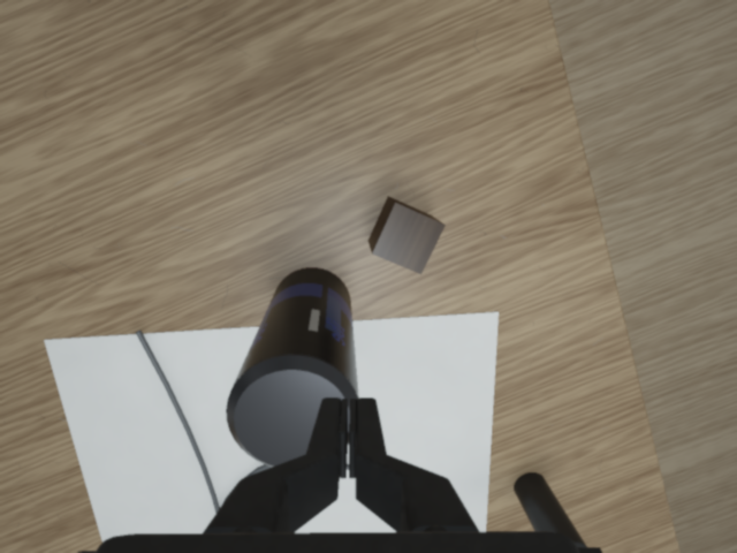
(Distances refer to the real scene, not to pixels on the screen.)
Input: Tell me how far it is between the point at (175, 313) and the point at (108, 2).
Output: 18.7cm
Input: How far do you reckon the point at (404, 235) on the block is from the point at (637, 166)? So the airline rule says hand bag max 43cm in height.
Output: 95.3cm
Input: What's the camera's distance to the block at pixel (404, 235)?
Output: 24.4cm
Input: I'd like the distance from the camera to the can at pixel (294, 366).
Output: 15.7cm
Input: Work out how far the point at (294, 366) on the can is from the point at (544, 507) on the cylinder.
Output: 26.6cm
